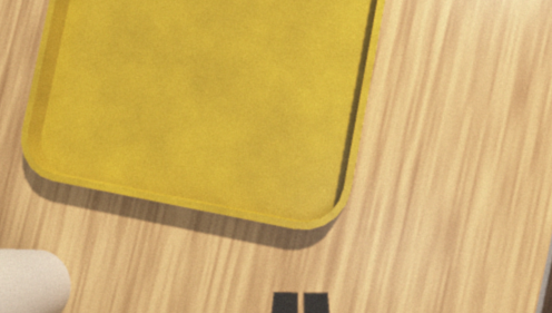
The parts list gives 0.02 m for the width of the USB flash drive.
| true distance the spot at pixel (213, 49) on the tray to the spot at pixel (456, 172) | 0.182 m. |
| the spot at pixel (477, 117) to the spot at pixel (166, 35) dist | 0.218 m. |
